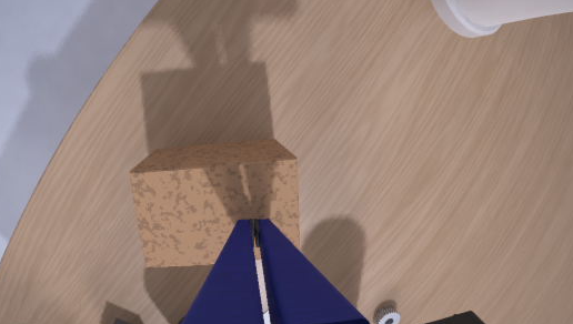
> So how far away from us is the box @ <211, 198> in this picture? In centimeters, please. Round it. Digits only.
16
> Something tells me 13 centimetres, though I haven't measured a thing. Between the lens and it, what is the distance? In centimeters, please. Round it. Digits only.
16
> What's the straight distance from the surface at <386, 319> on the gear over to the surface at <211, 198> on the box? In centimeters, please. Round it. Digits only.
23
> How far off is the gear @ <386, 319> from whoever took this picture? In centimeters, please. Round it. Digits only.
28
